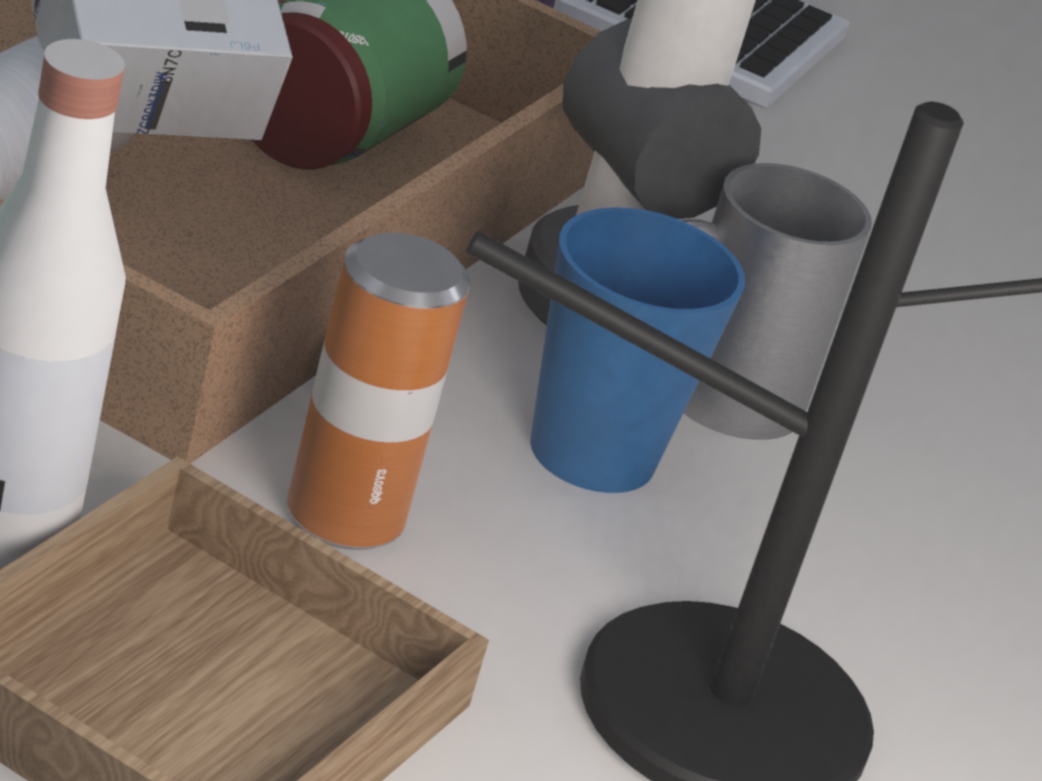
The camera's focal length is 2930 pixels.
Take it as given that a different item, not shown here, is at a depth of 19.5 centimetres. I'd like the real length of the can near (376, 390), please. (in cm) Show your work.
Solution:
Depth: about 123.7 cm
Edges: (333, 546), (416, 236)
Span in the image = sqrt((416 - 333)^2 + (546 - 236)^2) = 321 px
True span = depth * span in the image / focal length = 123.7 * 321 / 2930 = 13.6 cm
